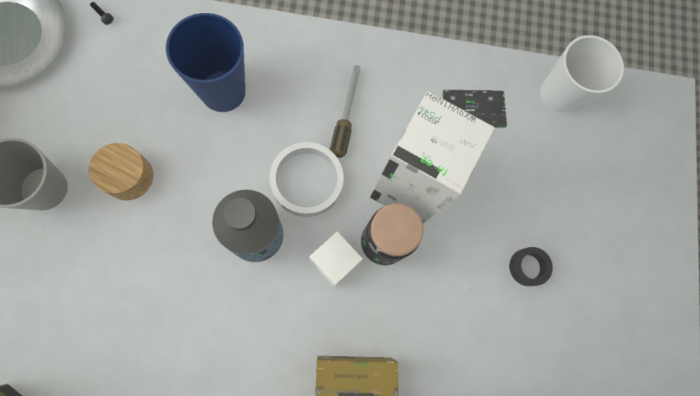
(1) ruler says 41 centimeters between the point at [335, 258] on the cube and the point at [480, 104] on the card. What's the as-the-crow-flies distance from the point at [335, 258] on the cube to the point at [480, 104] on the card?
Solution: 41 centimeters
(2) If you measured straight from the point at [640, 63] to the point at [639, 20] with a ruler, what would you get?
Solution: roughly 20.2 centimeters
